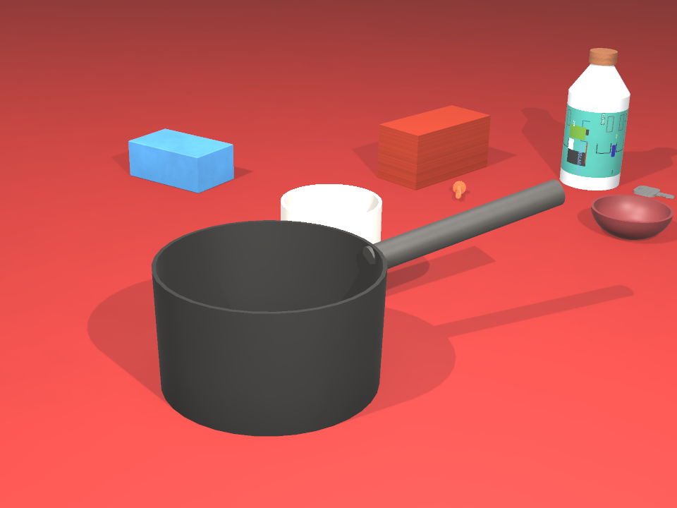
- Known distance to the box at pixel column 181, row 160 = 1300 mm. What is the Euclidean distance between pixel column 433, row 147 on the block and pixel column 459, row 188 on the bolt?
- 64 mm
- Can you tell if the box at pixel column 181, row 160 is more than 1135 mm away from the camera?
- yes
